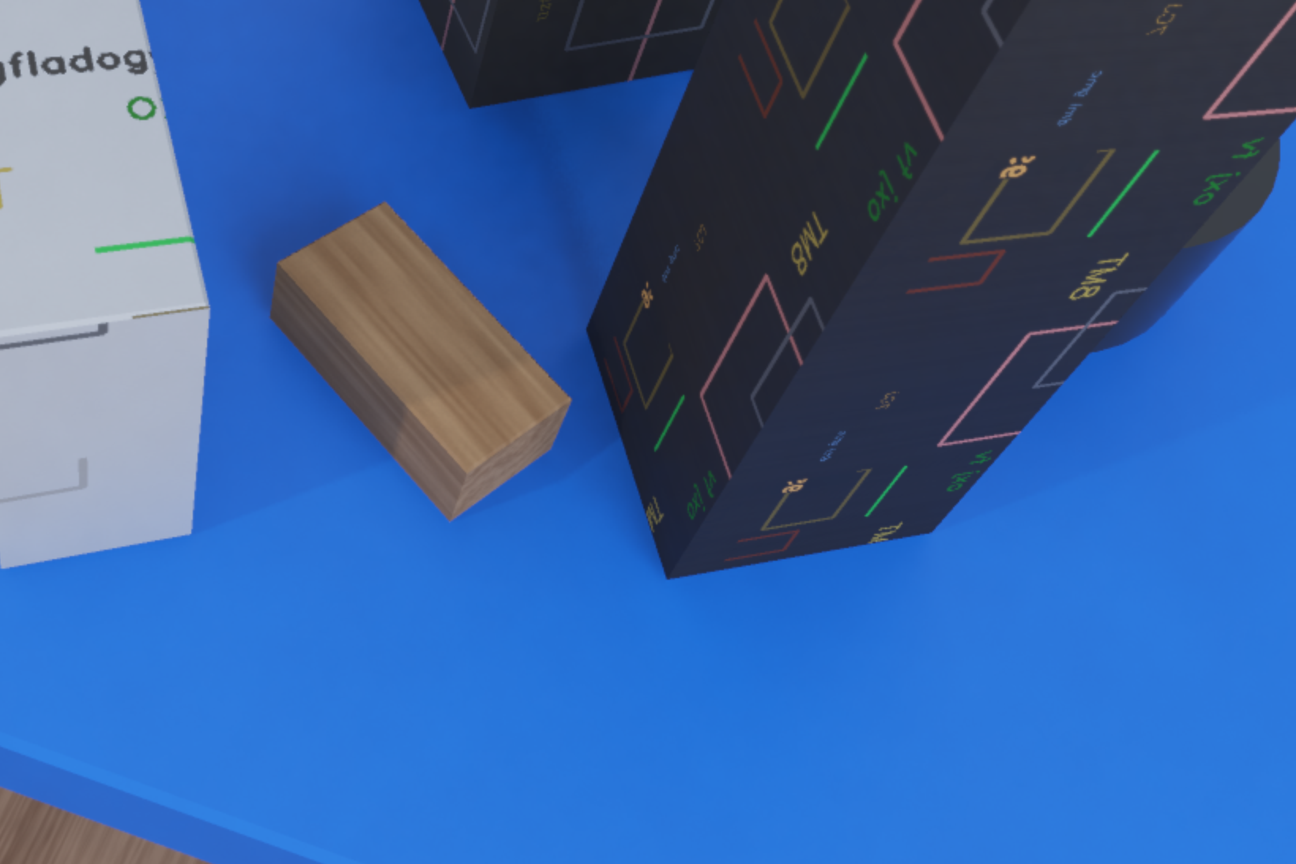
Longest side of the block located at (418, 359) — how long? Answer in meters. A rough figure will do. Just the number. 0.07
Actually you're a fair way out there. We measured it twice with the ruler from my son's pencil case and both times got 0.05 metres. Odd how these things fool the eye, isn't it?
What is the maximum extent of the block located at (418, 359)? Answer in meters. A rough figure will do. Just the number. 0.05
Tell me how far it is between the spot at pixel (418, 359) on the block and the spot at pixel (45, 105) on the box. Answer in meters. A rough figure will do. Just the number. 0.07
